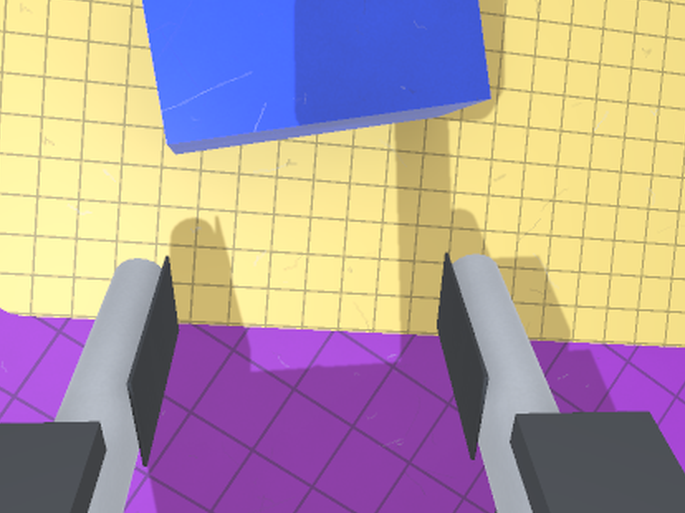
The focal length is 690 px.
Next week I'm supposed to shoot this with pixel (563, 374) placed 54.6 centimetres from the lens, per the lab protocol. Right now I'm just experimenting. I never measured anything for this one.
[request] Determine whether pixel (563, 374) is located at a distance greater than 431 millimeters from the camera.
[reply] no
